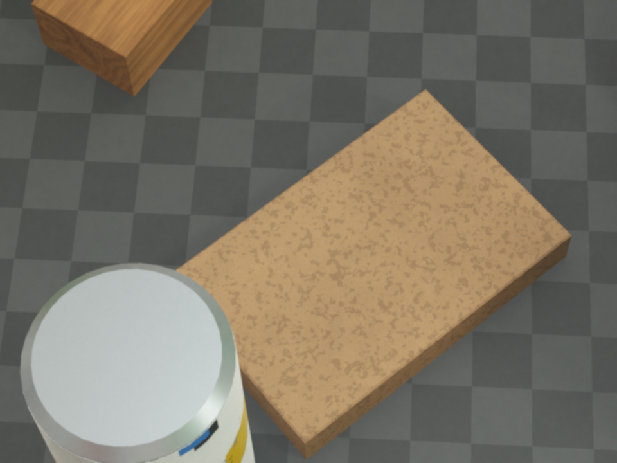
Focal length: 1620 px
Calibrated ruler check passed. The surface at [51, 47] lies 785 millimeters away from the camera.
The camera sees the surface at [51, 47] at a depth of 785 millimeters.
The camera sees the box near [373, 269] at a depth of 704 millimeters.
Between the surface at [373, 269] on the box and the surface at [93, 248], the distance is 131 millimeters.
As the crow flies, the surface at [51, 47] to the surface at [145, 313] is 255 millimeters.
